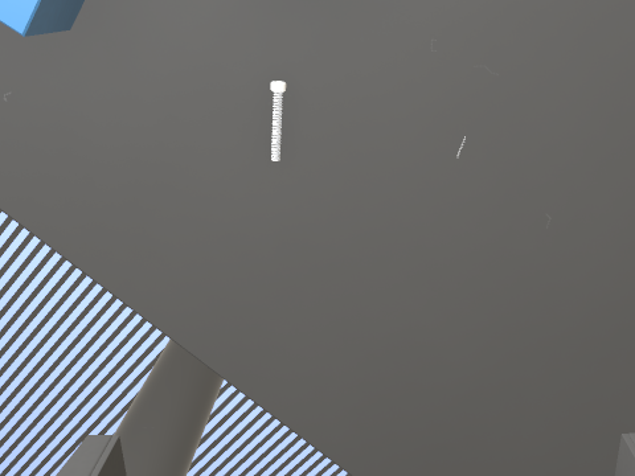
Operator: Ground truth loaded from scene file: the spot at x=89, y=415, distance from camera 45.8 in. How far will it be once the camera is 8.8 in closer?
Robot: 37 in
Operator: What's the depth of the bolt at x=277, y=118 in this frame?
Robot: 8.6 in
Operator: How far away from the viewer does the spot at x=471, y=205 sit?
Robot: 8.9 in
